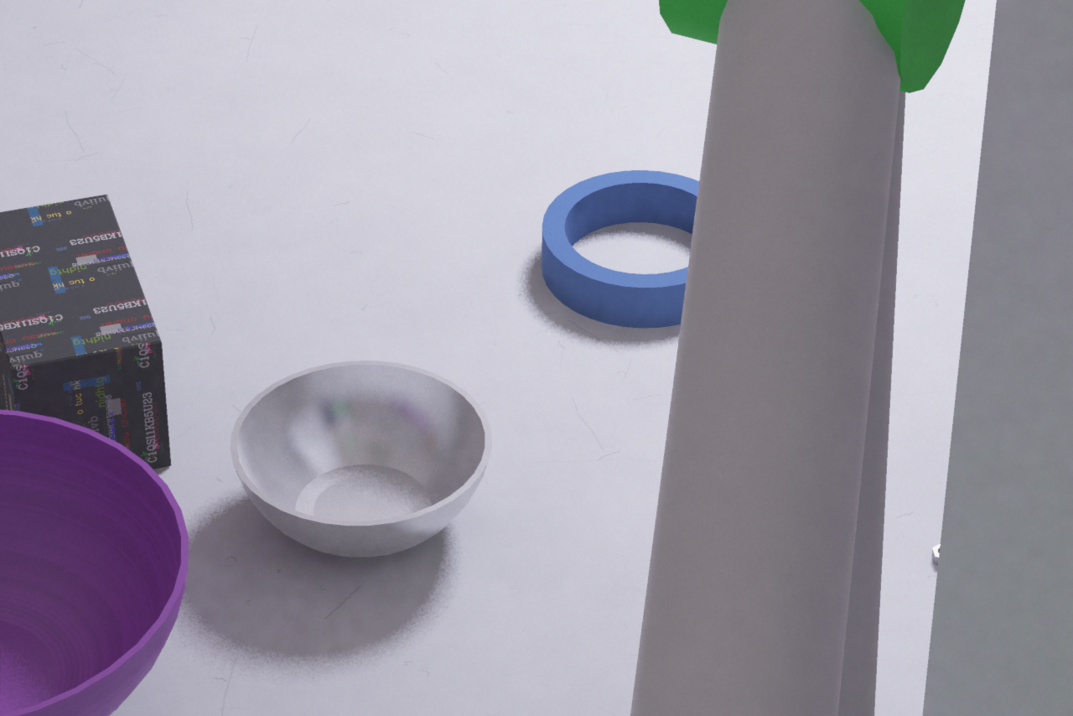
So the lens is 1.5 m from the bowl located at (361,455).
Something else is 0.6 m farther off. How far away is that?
2.1 m.
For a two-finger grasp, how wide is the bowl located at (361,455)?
0.11 m.
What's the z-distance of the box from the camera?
1.47 m.
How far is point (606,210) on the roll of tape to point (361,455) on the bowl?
0.21 m.
